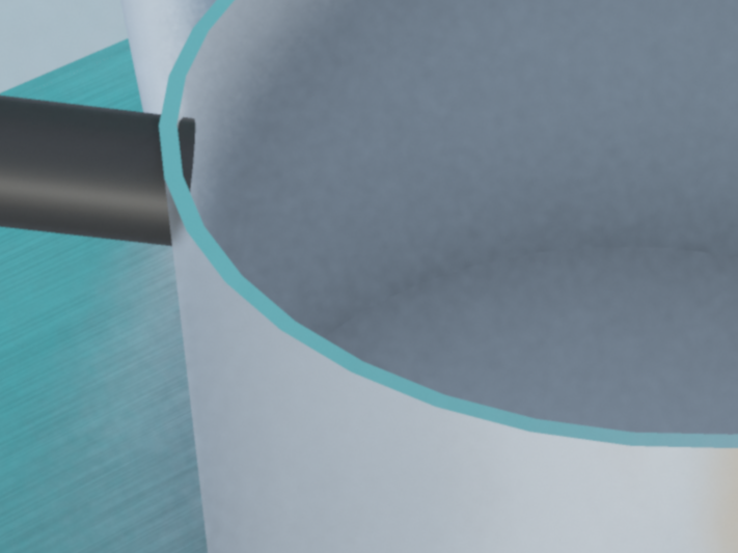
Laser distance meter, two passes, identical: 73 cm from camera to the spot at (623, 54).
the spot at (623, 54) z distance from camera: 73 cm
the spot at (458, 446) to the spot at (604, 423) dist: 18 cm
